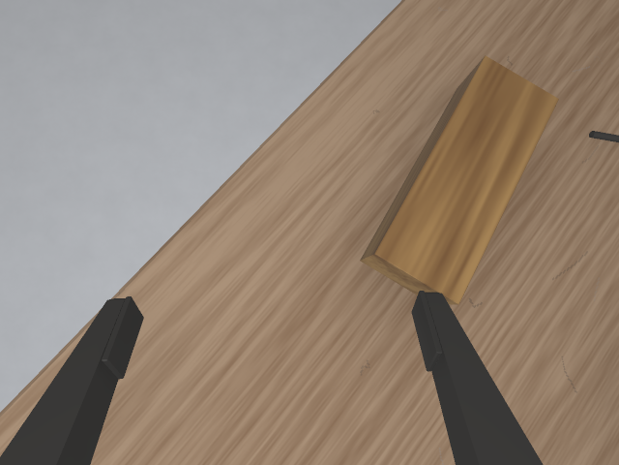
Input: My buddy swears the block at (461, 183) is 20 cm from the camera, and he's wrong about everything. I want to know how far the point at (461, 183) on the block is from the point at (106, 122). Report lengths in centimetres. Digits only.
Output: 94.8
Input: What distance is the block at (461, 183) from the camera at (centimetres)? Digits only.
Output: 14.9
